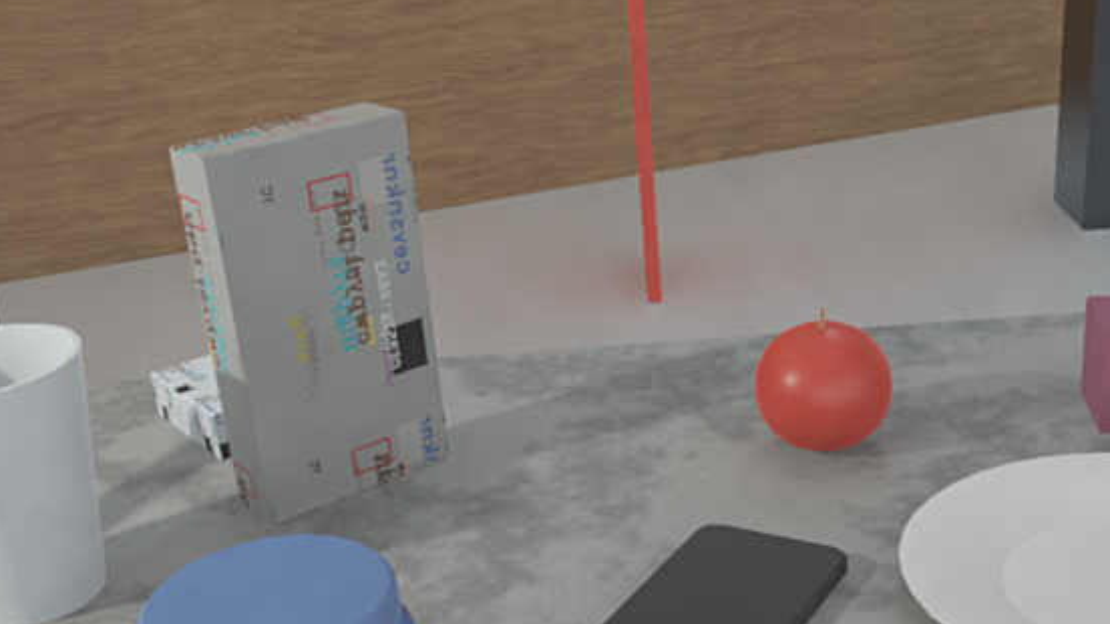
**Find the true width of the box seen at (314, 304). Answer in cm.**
11cm.

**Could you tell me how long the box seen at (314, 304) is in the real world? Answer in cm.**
18.7cm.

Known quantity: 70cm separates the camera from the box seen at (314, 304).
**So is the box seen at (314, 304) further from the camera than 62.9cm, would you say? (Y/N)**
Y.

